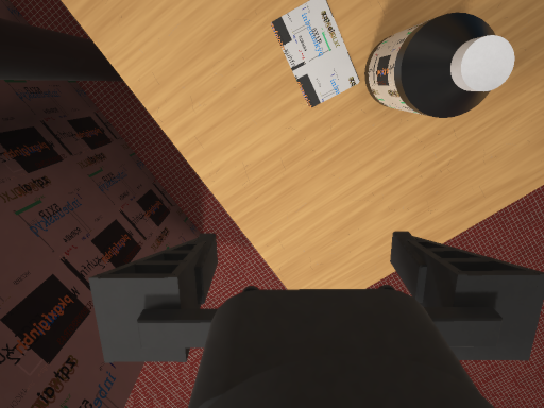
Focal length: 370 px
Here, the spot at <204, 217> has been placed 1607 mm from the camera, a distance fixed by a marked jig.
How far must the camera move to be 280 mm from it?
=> 1327 mm
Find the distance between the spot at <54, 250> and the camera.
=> 850 mm
